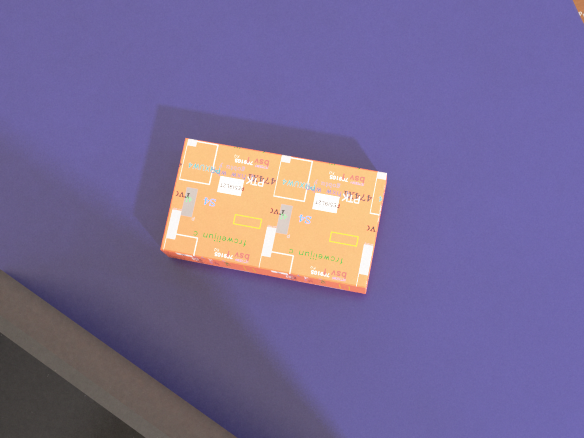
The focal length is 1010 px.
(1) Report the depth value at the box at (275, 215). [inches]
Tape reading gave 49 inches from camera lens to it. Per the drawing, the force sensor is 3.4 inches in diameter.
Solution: 49 inches
